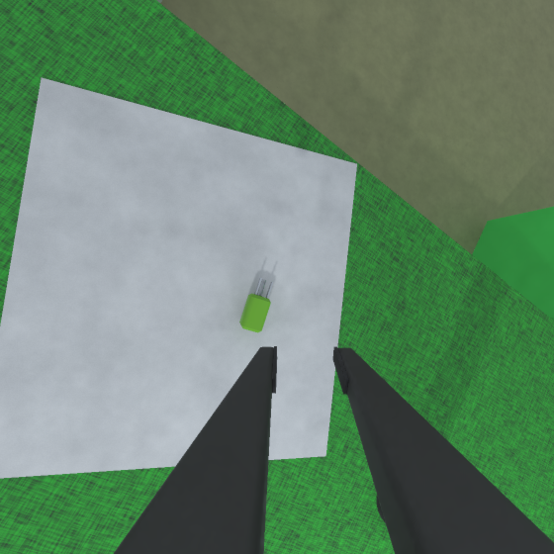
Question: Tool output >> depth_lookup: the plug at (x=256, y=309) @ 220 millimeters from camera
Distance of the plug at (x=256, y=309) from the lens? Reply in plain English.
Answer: The depth of the plug at (x=256, y=309) is 220 millimeters.

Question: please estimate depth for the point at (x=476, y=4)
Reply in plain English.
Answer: Relative to the camera, the point at (x=476, y=4) sits at a depth of 1268 millimeters.

